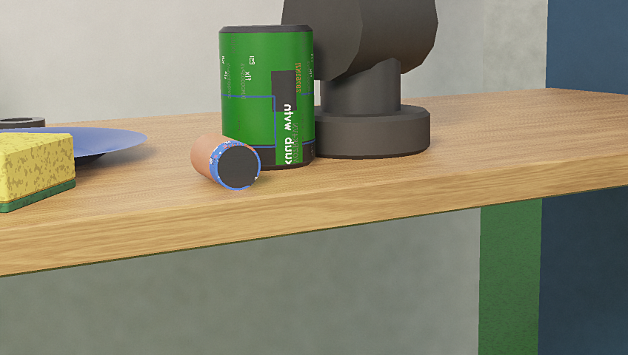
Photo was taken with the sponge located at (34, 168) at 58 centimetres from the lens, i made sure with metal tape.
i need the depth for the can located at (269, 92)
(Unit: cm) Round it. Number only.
67
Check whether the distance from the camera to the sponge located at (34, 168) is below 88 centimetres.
Yep.
